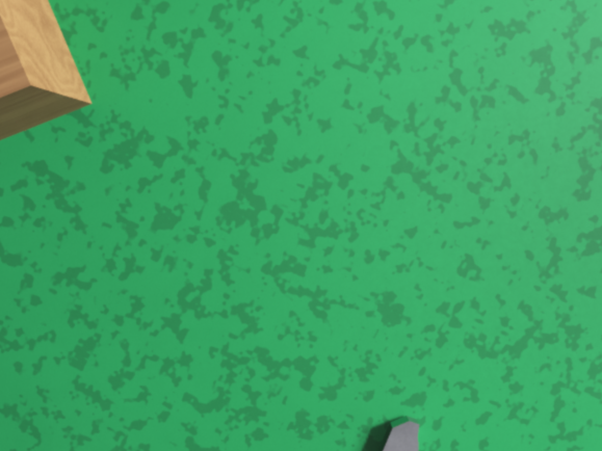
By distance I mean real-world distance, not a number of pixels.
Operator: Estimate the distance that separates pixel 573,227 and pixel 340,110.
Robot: about 6.1 cm
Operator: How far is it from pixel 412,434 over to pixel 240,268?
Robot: about 5.7 cm
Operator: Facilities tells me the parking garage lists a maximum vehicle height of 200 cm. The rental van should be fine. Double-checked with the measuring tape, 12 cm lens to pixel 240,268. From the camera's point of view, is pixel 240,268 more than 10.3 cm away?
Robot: yes
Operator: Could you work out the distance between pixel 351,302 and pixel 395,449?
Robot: about 3.5 cm
